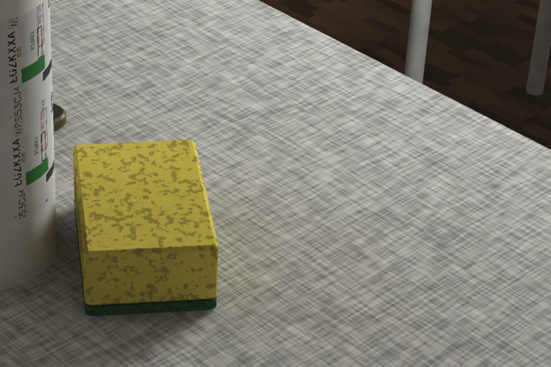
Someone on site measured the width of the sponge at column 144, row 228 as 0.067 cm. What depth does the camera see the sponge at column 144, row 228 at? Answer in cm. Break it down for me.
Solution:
0.067 cm can't be right, so I'll go by the picture.
Actual size ≈ 6.7 cm
Opposite edges: (77, 231), (213, 223)
Size in the image = sqrt((213 - 77)^2 + (231 - 223)^2) = 136 px
Focal length ≈ 1610 px
Depth = focal length * actual size / size in the image = 1610 * 6.7 / 136 = 79.3 cm
